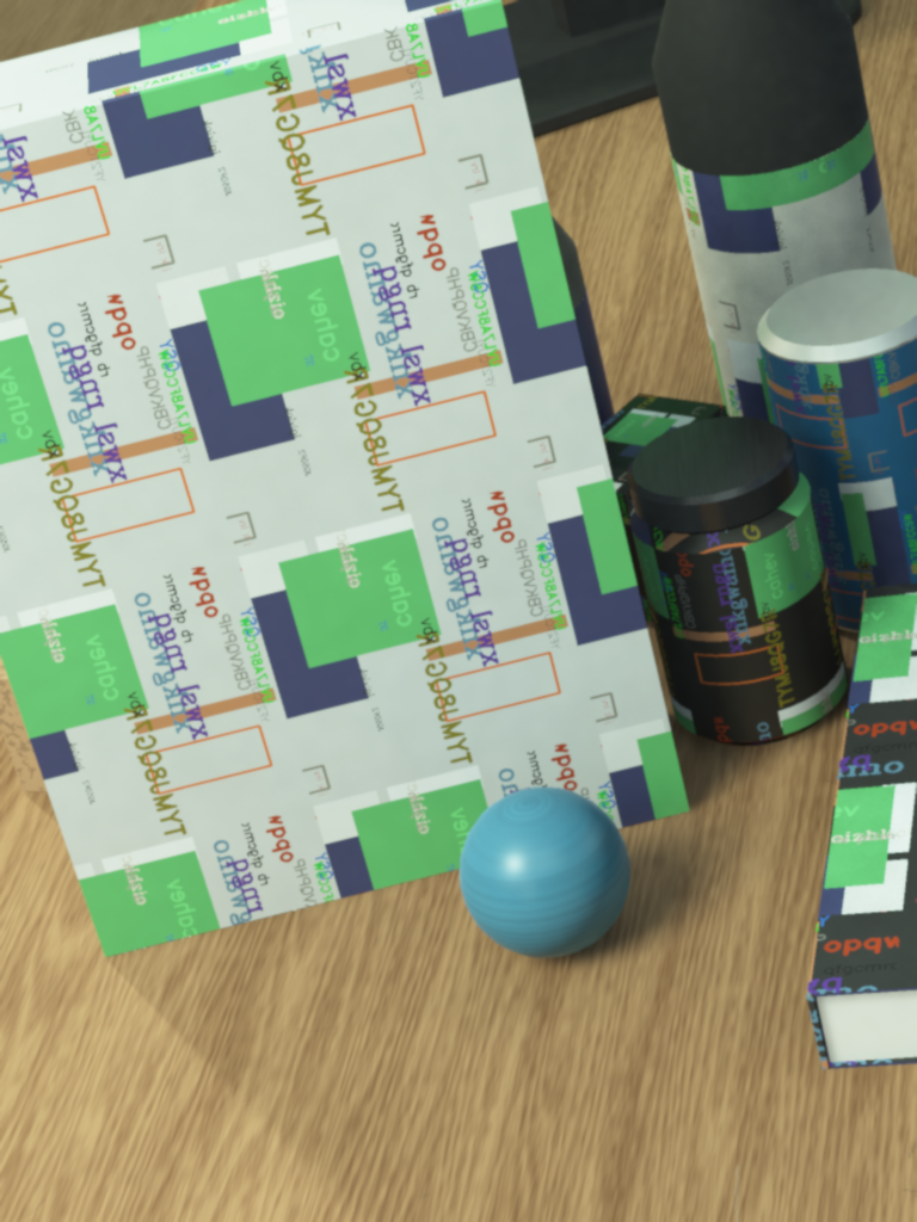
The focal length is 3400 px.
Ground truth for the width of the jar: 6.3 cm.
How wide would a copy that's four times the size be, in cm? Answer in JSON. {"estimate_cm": 25.2}
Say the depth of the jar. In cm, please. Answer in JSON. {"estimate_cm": 116.8}
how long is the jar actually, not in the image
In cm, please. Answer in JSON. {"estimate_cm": 11.6}
